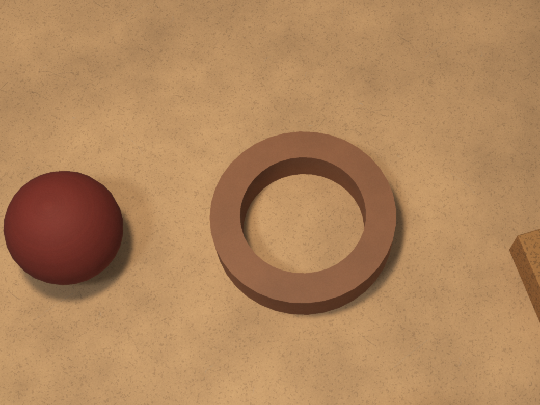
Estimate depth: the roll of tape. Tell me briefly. I'd say 20.3 inches.
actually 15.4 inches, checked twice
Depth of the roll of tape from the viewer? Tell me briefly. No need to estimate: it's 15.4 inches.
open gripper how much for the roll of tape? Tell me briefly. 3.3 inches
